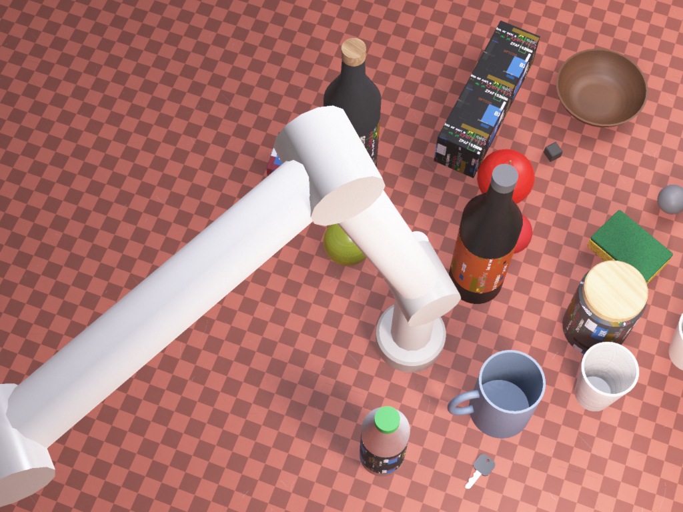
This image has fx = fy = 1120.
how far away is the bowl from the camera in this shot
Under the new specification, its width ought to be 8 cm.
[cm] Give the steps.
Real span ≈ 13.4 cm
Opposite edges: (556, 88), (647, 88)
Apparent span = 647 - 556 = 91 px
Depth = focal length * real span / apparent span = 1120 * 13.4 / 91 = 164.9 cm
